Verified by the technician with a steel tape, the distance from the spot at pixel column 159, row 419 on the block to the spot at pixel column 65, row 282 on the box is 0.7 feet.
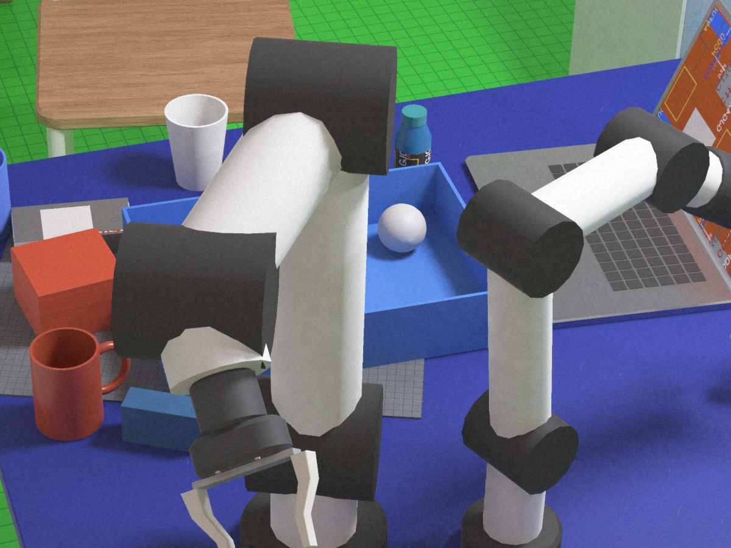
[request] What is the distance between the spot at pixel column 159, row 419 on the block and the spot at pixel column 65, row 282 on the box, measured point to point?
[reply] 0.7 feet.
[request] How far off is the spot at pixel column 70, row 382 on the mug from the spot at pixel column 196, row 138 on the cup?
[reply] 1.5 feet.
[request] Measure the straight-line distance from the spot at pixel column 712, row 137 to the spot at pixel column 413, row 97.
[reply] 5.9 feet.
